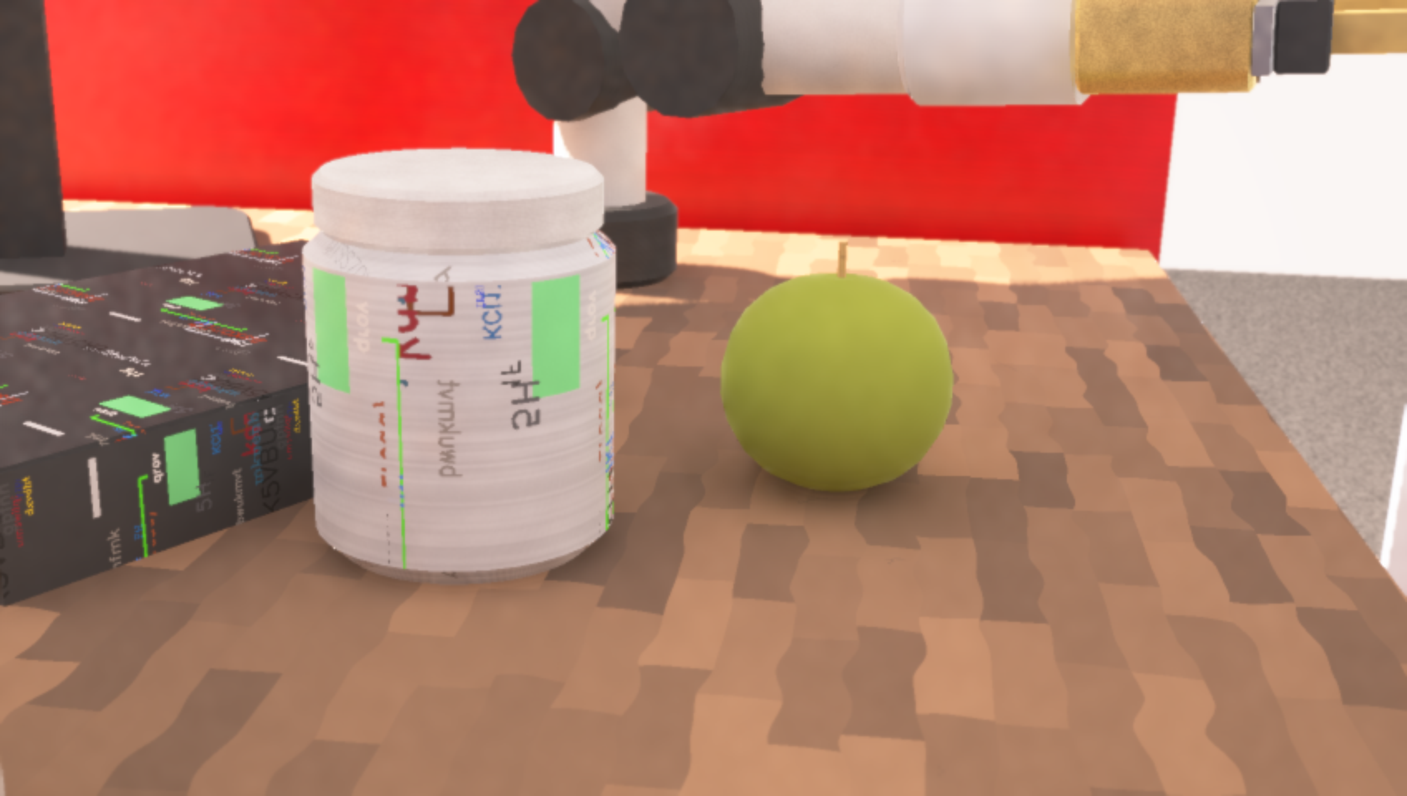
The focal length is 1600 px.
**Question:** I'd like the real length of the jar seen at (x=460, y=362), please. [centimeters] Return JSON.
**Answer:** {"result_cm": 11.2}

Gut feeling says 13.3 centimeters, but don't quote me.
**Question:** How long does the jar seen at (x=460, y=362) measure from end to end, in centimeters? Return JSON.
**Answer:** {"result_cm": 11.2}

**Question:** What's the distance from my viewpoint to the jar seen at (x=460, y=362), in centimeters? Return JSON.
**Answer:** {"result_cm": 37.4}

